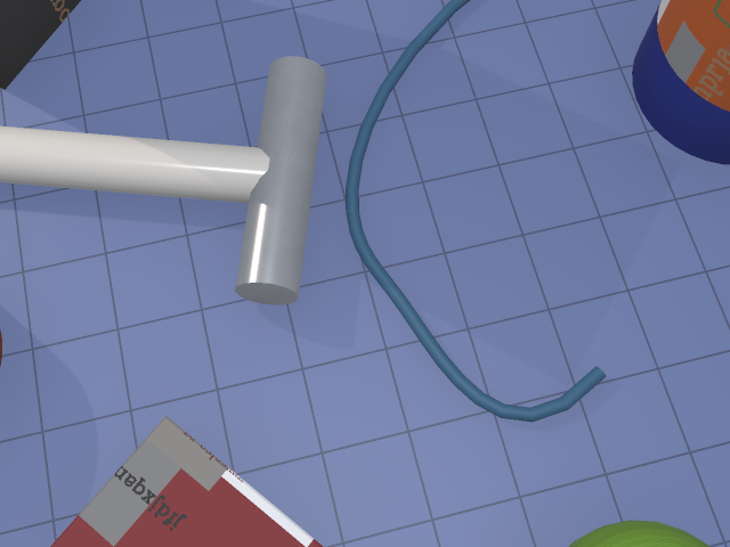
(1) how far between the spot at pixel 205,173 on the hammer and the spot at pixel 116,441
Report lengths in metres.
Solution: 0.118 metres
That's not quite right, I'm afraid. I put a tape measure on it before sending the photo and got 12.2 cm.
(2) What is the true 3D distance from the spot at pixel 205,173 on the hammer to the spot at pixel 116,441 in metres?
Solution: 0.122 metres
